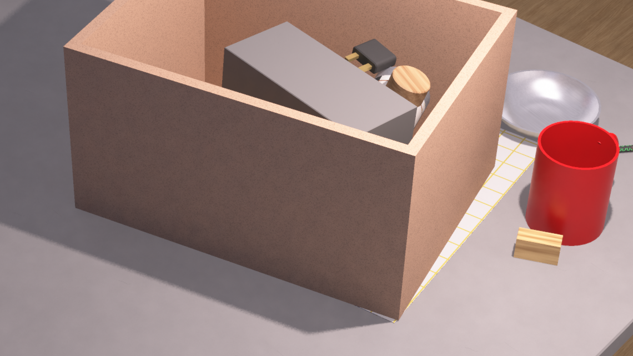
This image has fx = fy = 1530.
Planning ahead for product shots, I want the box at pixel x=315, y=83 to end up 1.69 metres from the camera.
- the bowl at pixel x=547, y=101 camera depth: 1.94 metres.
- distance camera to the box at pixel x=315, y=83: 1.63 metres.
